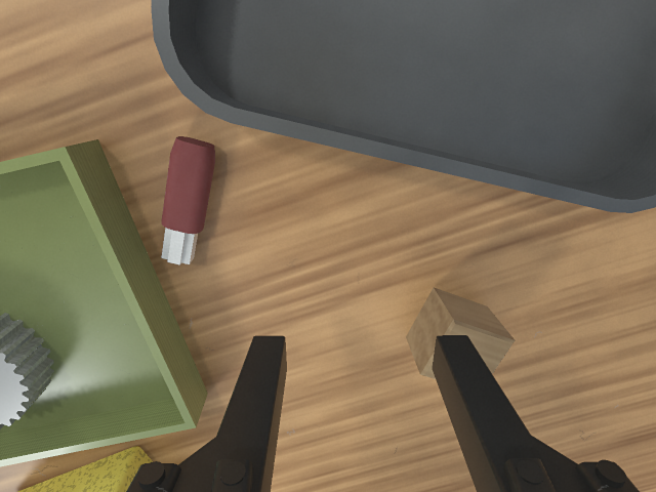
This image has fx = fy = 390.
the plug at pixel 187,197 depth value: 149 mm
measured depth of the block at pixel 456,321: 156 mm
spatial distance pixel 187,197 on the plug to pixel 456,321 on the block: 118 mm
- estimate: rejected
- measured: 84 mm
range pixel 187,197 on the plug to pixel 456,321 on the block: 84 mm
